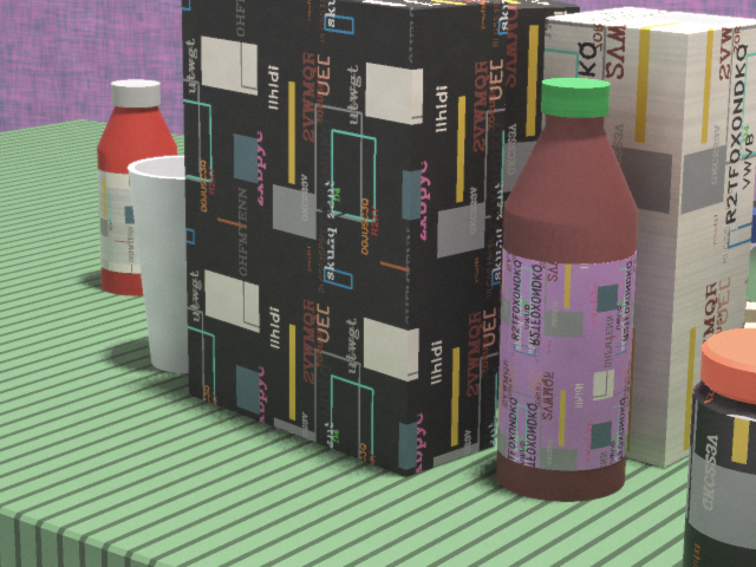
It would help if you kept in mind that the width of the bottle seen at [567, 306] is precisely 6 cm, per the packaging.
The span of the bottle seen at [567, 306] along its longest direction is 19 cm.
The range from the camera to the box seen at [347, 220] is 82 cm.
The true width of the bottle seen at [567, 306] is 6 cm.
